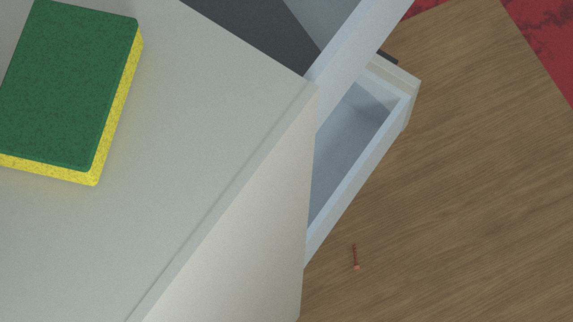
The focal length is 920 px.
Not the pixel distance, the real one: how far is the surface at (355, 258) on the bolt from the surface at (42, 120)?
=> 28.4 in
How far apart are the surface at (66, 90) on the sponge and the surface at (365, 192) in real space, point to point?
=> 29.2 in
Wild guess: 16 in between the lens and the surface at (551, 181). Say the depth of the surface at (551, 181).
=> 48.2 in
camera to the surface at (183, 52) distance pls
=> 21.9 in
